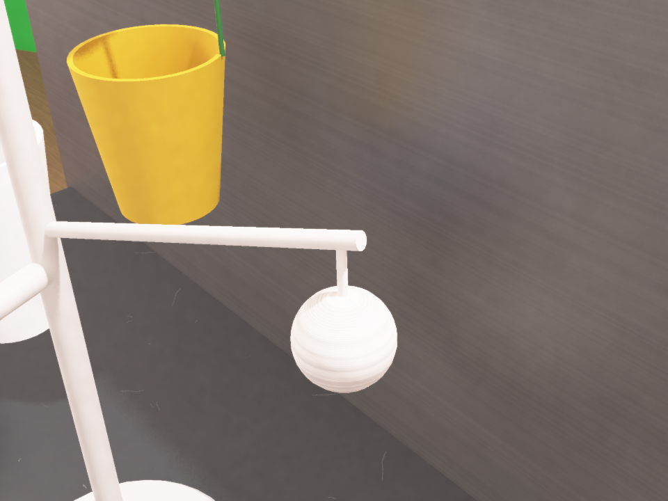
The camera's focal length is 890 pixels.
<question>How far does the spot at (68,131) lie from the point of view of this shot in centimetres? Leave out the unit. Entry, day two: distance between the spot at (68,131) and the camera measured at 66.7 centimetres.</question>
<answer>66.7</answer>
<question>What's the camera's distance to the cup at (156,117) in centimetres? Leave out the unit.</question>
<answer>35.1</answer>
